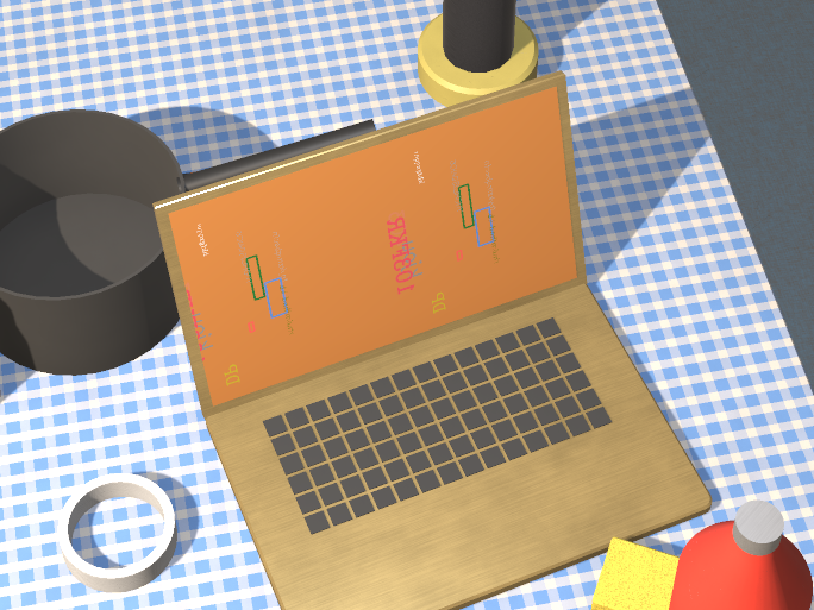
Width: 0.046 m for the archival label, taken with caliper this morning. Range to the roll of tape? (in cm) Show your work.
Actual size: about 9.0 cm
Endpoints: (61, 547), (174, 518)
Size in the image = sqrt((174 - 61)^2 + (547 - 518)^2) = 117 px
Focal length: about 2020 px
Depth = focal length * actual size / size in the image = 2020 * 9.0 / 117 = 155.4 cm
